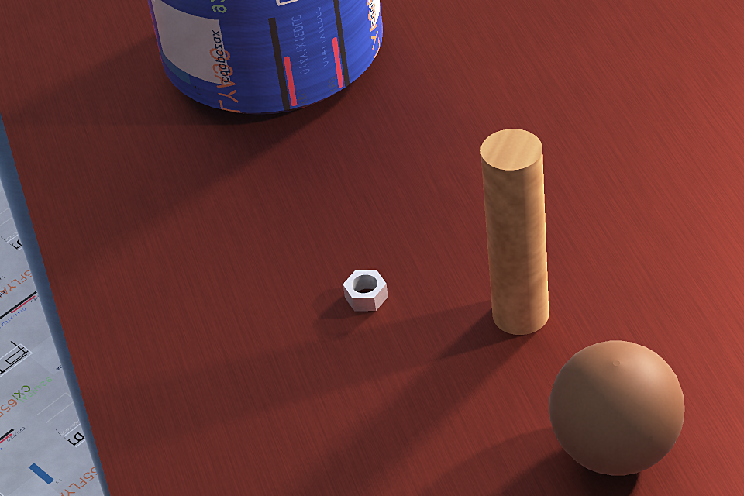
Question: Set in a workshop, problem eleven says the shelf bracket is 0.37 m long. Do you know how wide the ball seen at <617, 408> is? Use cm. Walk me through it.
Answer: Depth ≈ 53.8 cm
Endpoints: (549, 407), (683, 407)
Span in the image = 683 - 549 = 134 px
Focal length ≈ 1820 px
True span = depth · span in the image / focal length = 53.8 · 134 / 1820 = 4.0 cm
